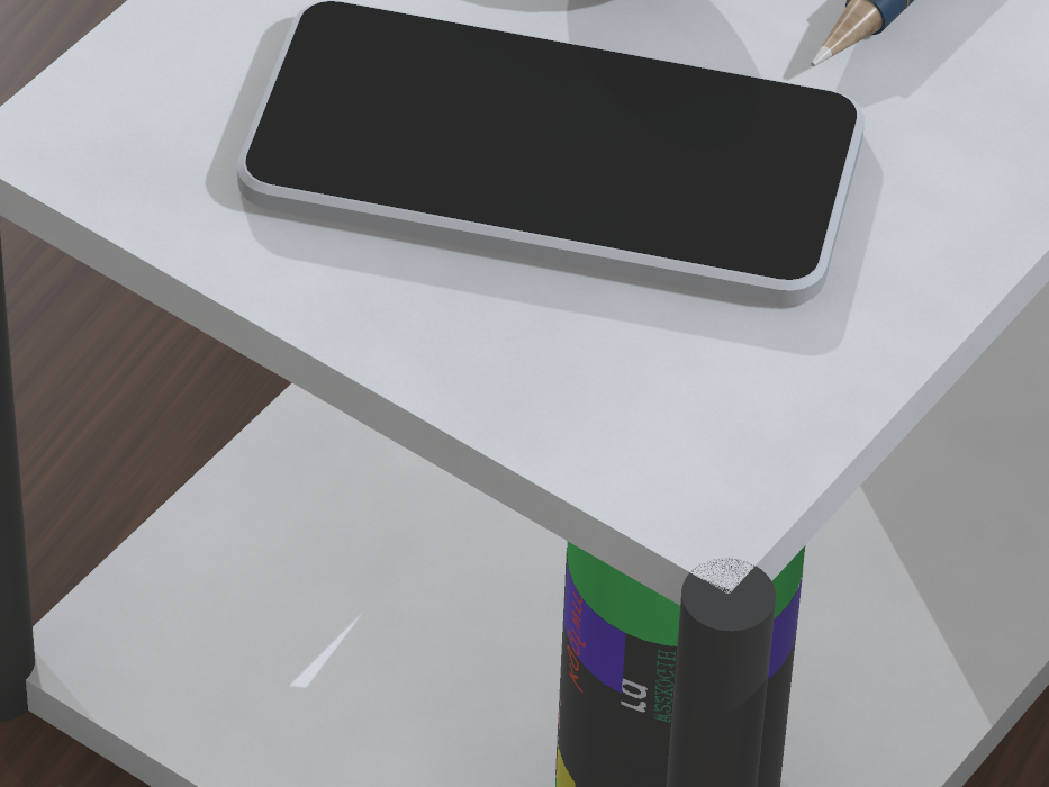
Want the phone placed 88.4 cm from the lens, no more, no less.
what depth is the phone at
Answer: approx. 112.2 cm
